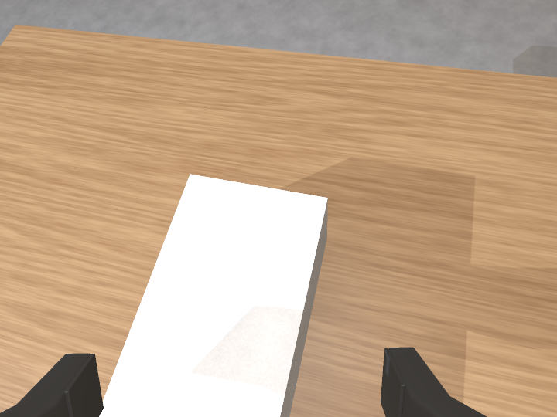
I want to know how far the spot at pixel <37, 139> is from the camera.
About 244 mm from the camera.

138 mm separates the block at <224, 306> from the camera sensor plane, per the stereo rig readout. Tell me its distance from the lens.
138 mm.

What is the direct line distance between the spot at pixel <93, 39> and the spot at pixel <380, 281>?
Straight line: 255 mm.

